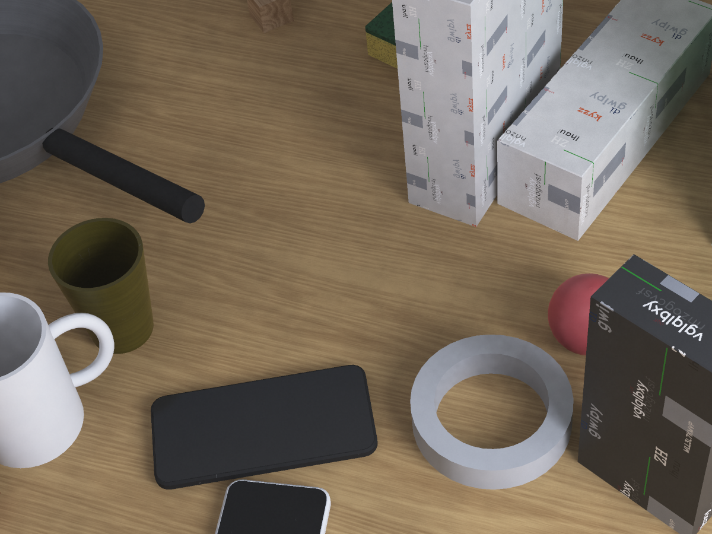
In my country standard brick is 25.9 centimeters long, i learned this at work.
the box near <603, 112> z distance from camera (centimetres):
99.7
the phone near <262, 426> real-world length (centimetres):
15.1
